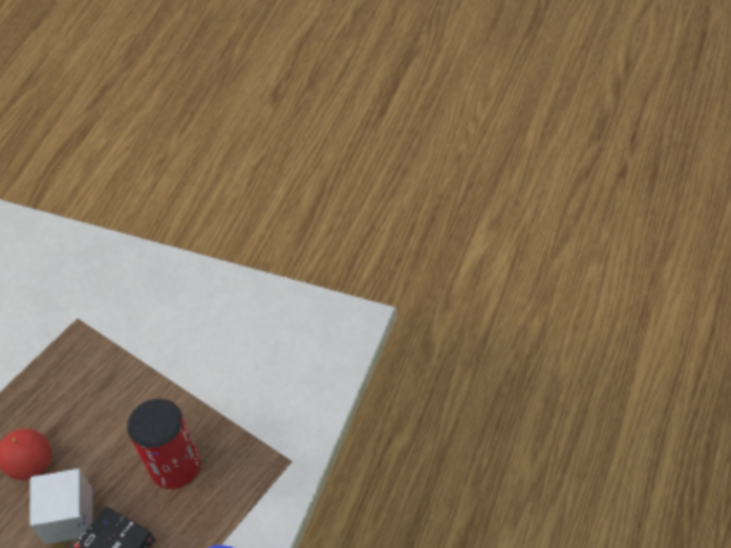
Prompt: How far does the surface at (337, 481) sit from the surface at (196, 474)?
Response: About 75 cm.

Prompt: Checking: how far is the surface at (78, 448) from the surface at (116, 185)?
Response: About 126 cm.

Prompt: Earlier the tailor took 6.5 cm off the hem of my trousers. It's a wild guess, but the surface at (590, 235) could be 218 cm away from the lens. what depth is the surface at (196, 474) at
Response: About 136 cm.

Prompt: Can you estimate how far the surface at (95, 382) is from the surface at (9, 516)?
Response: About 21 cm.

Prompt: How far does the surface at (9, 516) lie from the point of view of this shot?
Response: About 135 cm.

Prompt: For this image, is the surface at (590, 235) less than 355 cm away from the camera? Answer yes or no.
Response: Yes.

